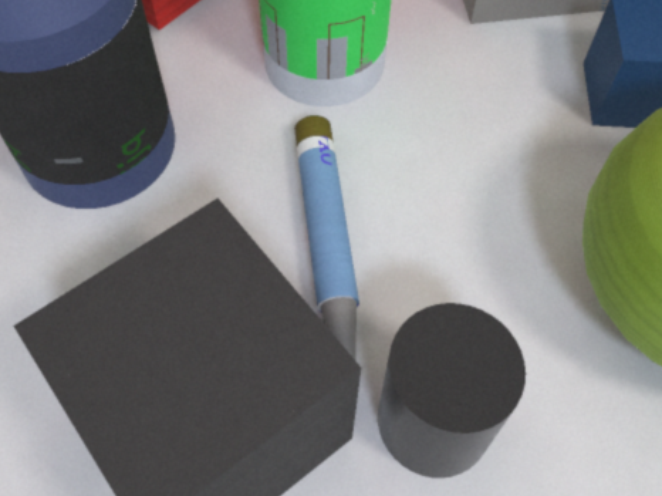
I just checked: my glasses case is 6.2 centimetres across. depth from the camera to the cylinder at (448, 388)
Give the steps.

True span ≈ 3.0 cm
Edges: (390, 352), (502, 427)
Span in pixels = √((502 − 390)² + (427 − 352)²) = 135 px
Focal length ≈ 770 px
Distance from the camera = focal length × true span ÷ span in pixels = 770 × 3.0 ÷ 135 = 17.1 cm
